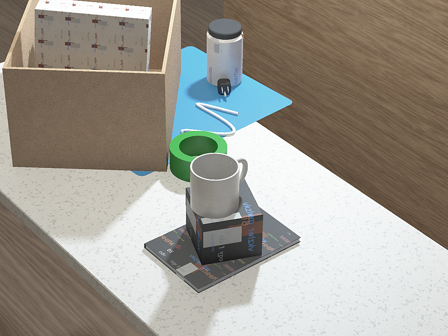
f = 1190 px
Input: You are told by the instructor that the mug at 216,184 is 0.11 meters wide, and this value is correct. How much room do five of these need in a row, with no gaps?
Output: 0.55 meters
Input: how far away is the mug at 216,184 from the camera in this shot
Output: 2.69 meters
